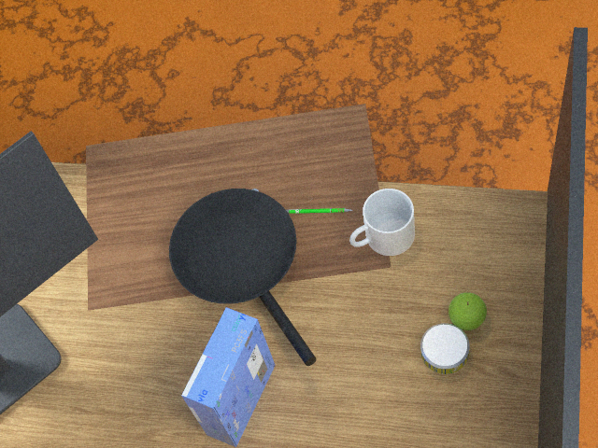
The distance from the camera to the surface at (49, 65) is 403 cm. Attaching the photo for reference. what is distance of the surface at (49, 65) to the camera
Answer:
403 cm
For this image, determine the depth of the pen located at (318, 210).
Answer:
262 cm
